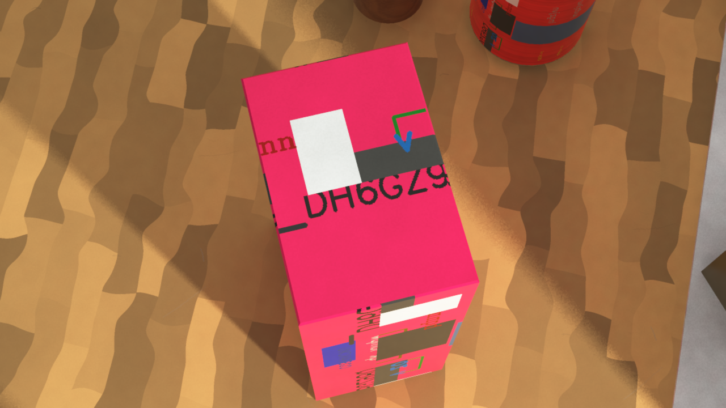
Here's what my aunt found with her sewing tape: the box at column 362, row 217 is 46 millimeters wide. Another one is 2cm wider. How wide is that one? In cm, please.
6.6cm
